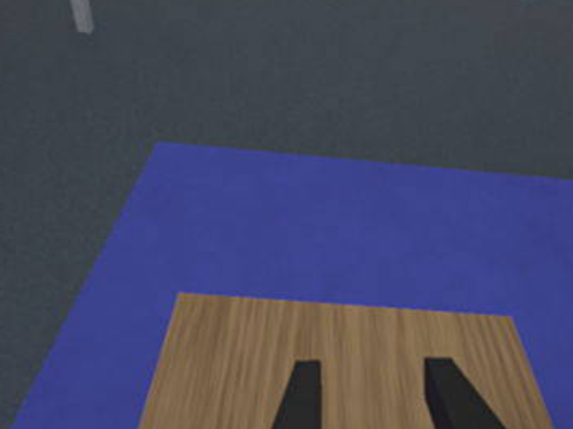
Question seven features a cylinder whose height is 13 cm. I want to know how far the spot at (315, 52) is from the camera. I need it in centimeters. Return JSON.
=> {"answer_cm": 274.2}
